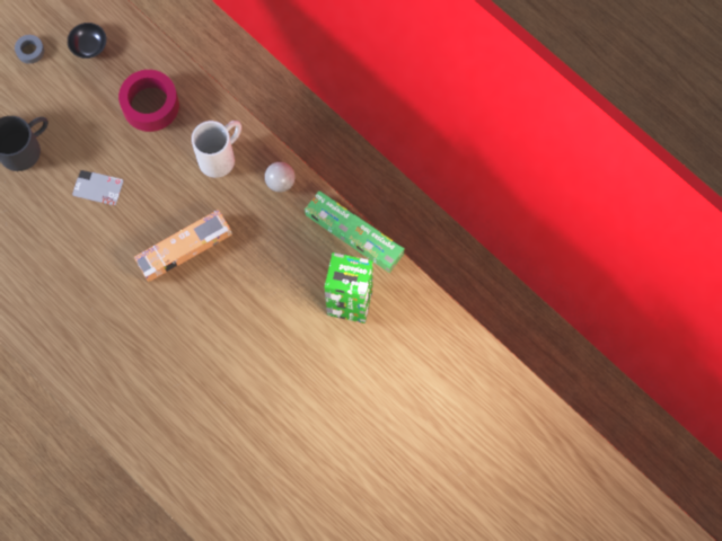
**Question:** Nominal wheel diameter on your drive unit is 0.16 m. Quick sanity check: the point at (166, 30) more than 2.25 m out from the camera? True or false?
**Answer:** true

